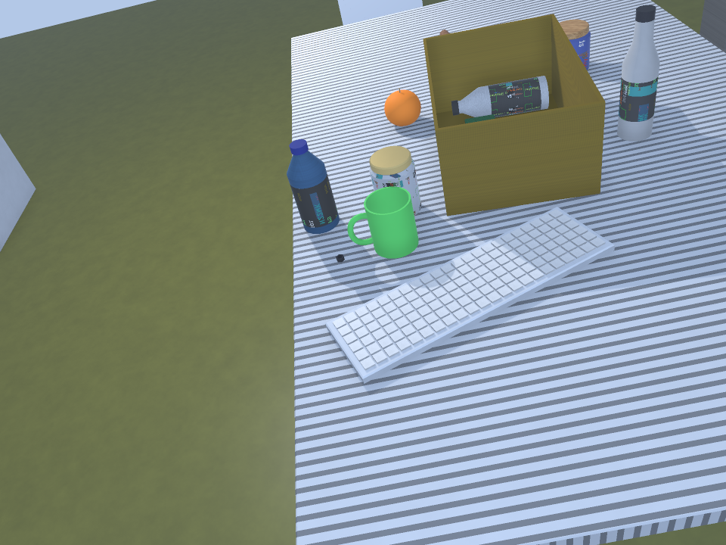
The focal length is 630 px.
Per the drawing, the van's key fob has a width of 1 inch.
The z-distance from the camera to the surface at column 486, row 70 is 52 inches.
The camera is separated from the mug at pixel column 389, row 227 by 39 inches.
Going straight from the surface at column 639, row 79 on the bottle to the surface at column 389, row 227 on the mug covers 20 inches.
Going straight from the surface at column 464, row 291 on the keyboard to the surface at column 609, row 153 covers 17 inches.
